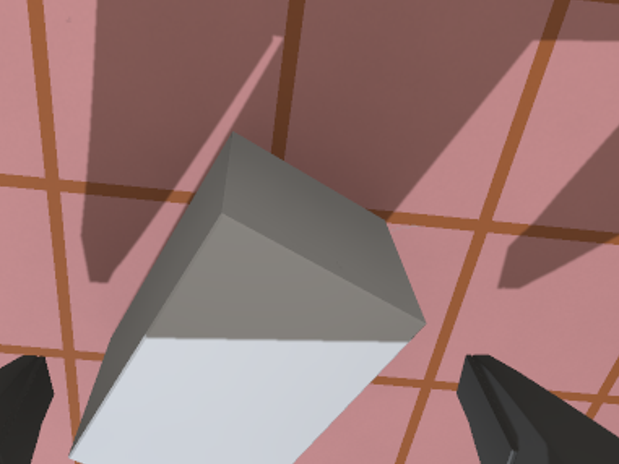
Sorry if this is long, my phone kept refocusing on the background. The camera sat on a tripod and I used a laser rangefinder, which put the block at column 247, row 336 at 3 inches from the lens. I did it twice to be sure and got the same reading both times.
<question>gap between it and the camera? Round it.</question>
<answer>3 inches</answer>
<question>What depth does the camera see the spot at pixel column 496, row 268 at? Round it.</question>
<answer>approx. 4 inches</answer>
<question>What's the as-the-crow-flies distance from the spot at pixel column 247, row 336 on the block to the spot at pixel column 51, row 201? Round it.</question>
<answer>approx. 2 inches</answer>
